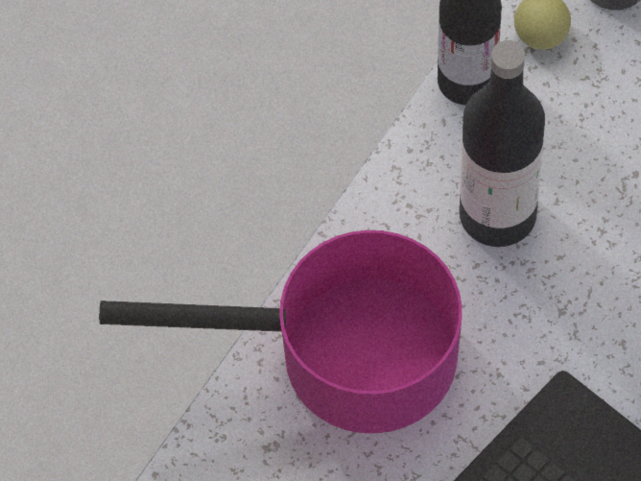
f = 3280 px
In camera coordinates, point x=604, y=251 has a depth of 3.18m.
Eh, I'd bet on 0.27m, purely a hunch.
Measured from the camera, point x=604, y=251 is 3.18m away.
